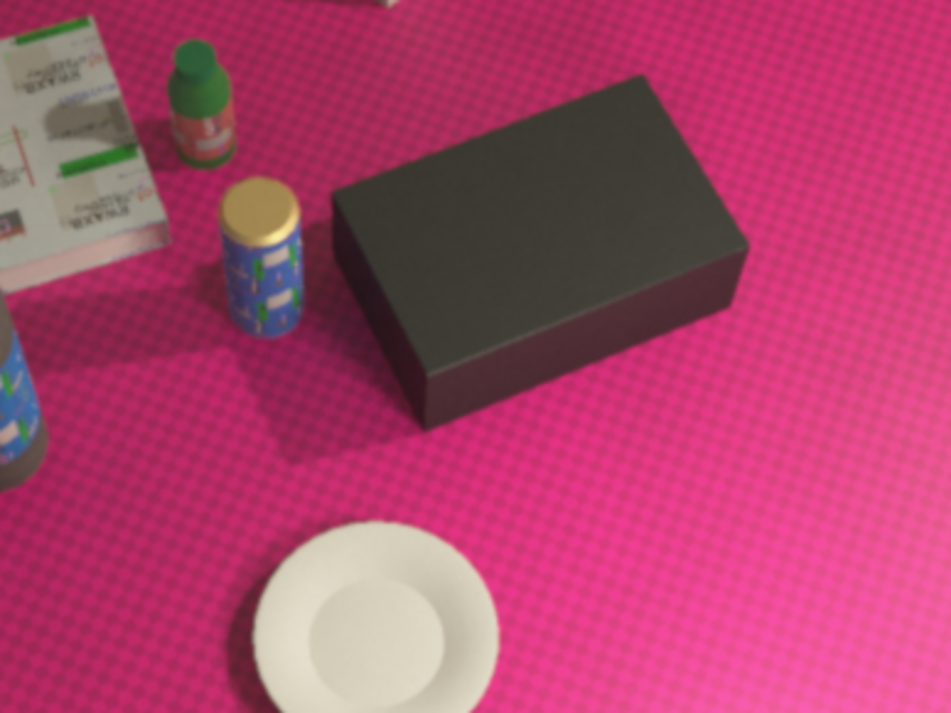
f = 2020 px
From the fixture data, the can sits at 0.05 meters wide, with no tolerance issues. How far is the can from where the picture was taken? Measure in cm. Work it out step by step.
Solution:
Actual span = 5.0 cm (your figure)
Edge pixels: (224, 260), (300, 255)
Span in pixels = √((300 − 224)² + (260 − 255)²) = 76 px
Distance = focal length × actual span ÷ span in pixels = 2020 × 5.0 ÷ 76 = 132.9 cm
